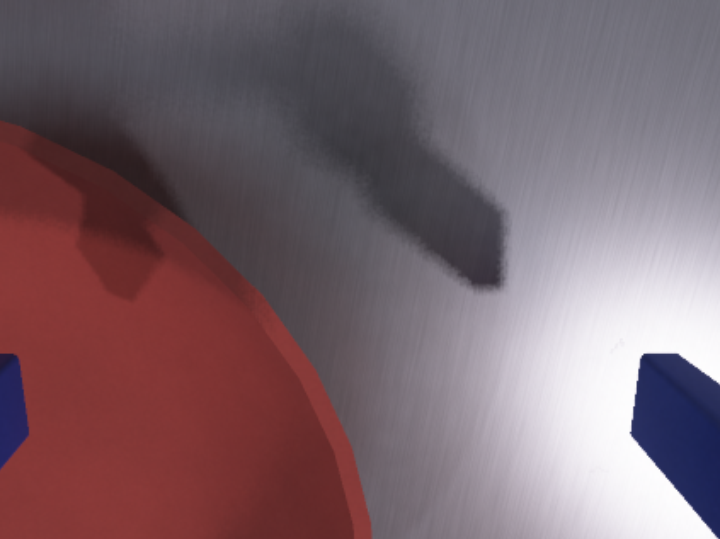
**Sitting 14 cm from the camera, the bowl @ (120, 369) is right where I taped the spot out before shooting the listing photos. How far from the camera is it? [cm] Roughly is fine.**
14 cm

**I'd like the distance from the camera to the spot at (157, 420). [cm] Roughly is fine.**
about 14 cm

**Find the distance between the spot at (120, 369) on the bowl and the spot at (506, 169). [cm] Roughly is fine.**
about 9 cm

